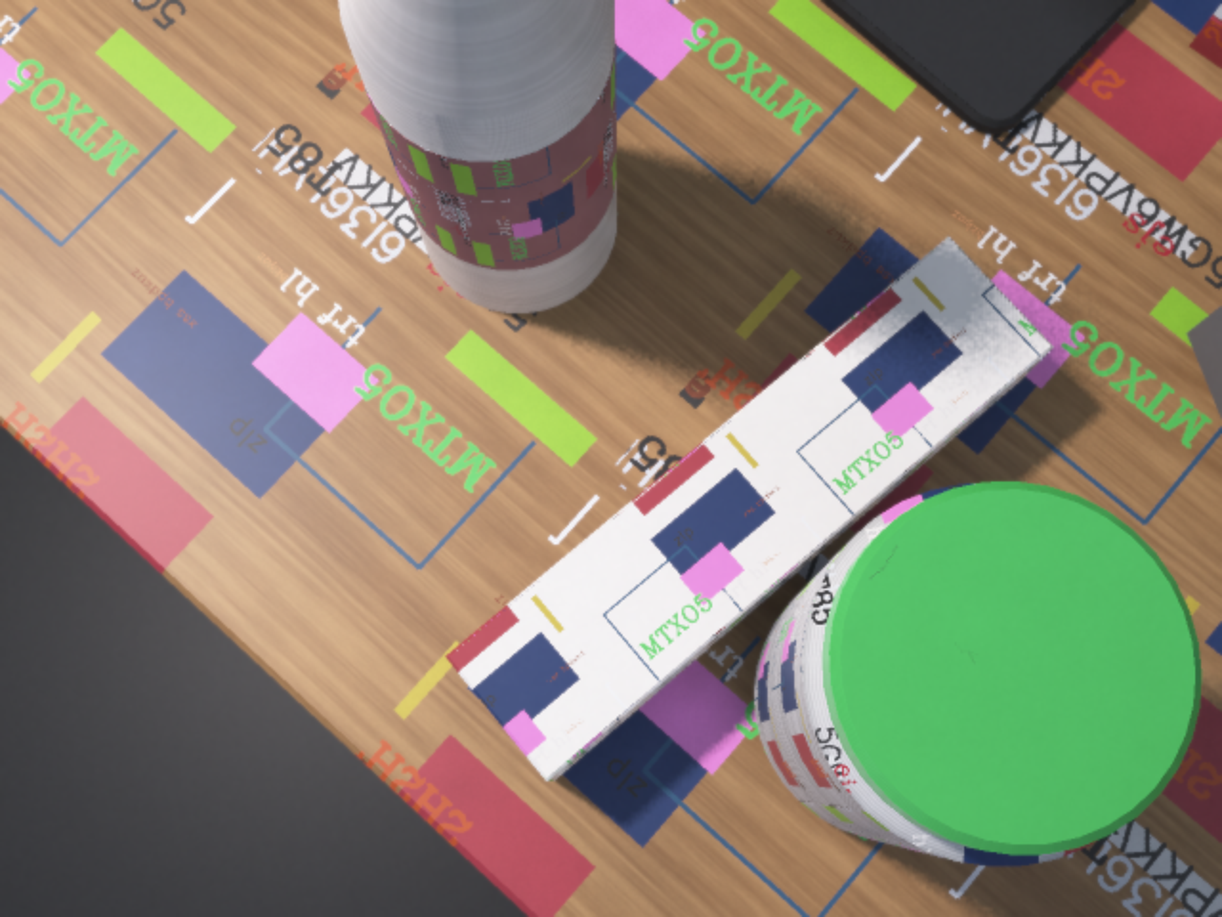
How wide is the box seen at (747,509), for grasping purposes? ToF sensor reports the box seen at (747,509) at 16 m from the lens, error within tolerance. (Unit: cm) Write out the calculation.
16 m can't be right, so I'll go by the picture.
Depth ≈ 40.3 cm
Opposite edges: (699, 446), (802, 566)
Size in pixels = √((802 − 699)² + (566 − 446)²) = 158 px
Focal length ≈ 1500 px
Actual size = depth × size in pixels / focal length = 40.3 × 158 / 1500 = 4.2 cm
